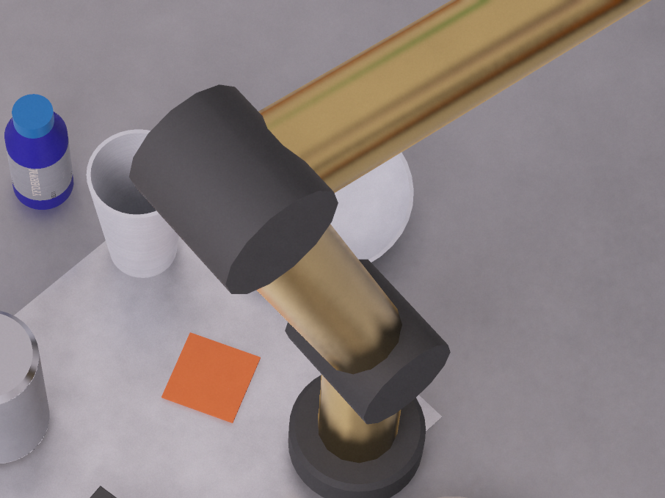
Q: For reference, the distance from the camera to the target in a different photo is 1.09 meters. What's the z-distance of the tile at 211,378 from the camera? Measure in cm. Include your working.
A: True size ≈ 5.6 cm
Endpoints: (176, 364), (246, 390)
Apparent size = √((246 - 176)² + (390 - 364)²) = 75 px
Focal length ≈ 2340 px
Depth = focal length × true size / apparent size = 2340 × 5.6 / 75 = 174.7 cm
